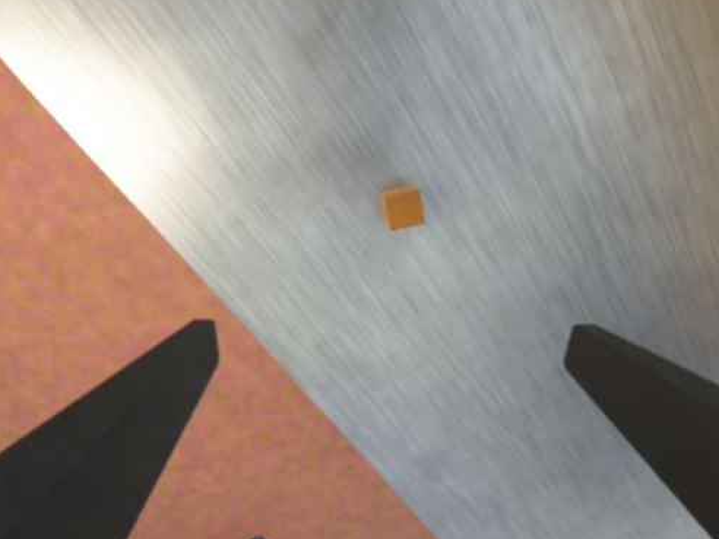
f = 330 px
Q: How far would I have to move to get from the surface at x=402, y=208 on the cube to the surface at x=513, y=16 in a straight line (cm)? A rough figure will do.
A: ~17cm.
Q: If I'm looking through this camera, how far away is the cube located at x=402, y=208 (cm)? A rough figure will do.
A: ~27cm.
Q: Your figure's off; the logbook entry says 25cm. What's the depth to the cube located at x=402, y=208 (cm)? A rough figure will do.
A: 25cm.
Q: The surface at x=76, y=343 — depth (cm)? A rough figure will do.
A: ~110cm.
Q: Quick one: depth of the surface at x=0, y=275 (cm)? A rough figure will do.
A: ~101cm.
